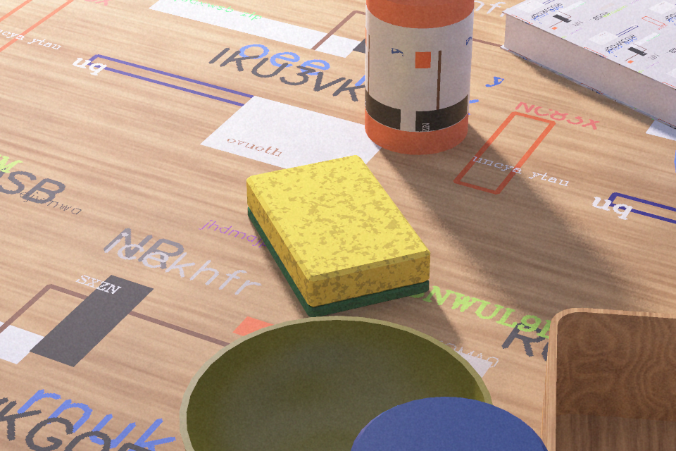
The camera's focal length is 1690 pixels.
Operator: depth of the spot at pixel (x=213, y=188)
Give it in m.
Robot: 0.922 m.
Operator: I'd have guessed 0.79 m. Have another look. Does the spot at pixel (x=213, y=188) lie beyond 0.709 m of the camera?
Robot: Yes.
